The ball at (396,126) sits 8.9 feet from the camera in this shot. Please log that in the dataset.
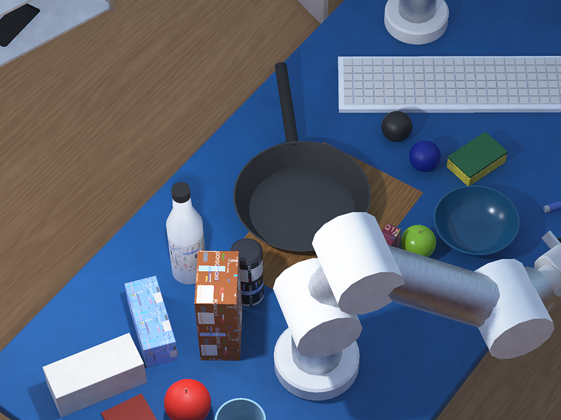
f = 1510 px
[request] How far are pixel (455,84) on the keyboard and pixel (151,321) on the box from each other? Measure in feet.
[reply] It comes to 2.5 feet.
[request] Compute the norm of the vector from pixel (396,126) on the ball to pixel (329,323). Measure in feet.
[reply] I get 1.8 feet.
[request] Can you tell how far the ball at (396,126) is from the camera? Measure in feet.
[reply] The answer is 8.9 feet.
